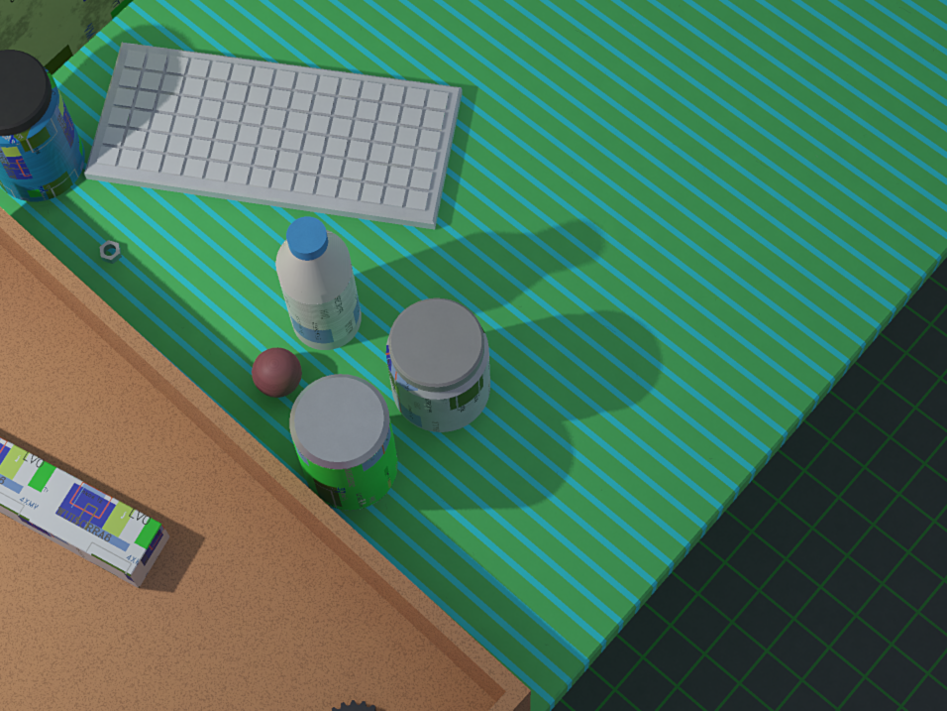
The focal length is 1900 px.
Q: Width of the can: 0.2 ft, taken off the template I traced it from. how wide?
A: 0.2 ft wide.
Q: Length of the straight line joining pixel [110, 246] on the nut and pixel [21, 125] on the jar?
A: I get 0.4 ft.
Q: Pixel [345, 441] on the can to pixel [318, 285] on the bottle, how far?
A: I get 0.3 ft.
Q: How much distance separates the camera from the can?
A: 3.9 ft from the camera.
